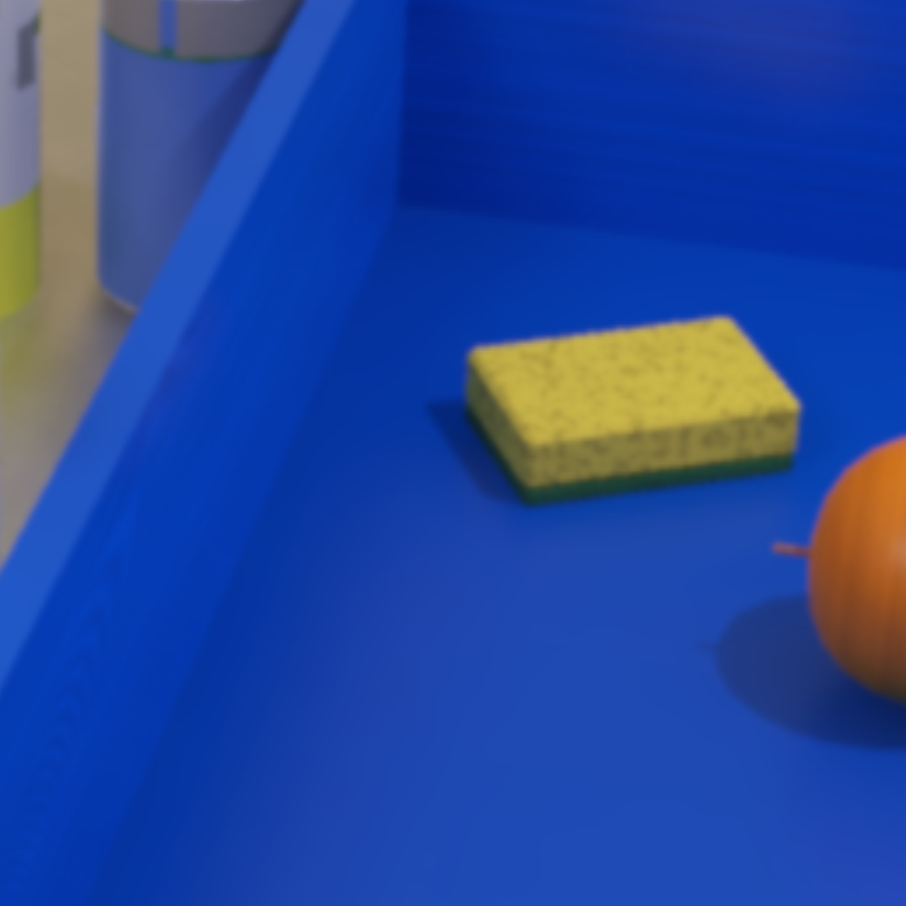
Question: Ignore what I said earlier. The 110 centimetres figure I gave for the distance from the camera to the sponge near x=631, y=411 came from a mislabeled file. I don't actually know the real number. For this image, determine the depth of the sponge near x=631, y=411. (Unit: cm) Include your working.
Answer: Real size ≈ 9.4 cm
Edge pixels: (479, 431), (788, 392)
Size in the image = √((788 − 479)² + (431 − 392)²) = 311 px
Focal length ≈ 4100 px
Depth = focal length × real size / size in the image = 4100 × 9.4 / 311 = 123.9 cm
